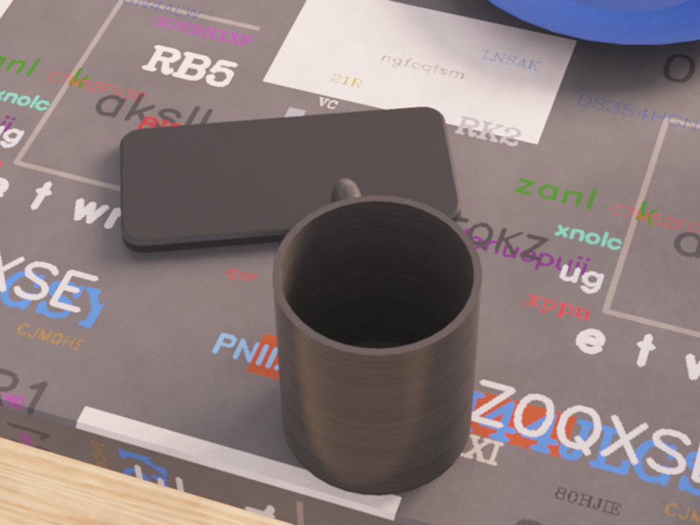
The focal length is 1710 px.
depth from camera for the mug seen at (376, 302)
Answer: 71.9 cm
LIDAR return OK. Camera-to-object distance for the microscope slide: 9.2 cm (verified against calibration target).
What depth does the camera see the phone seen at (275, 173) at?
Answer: 80 cm
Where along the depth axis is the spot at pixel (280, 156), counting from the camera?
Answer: 80.7 cm
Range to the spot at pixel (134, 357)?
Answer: 74 cm
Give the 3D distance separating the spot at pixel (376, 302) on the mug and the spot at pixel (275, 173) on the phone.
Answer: 10.9 cm
